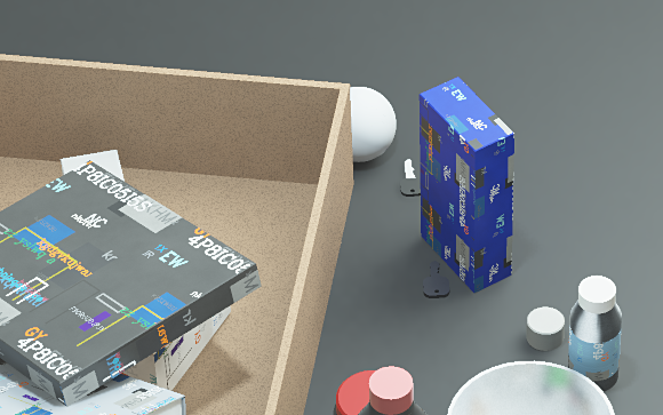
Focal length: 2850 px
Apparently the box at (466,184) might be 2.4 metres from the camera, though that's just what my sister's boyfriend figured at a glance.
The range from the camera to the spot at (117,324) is 2.23 metres.
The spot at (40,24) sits 2.69 metres from the camera.
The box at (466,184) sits 2.35 metres from the camera.
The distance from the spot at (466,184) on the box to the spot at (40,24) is 0.54 metres.
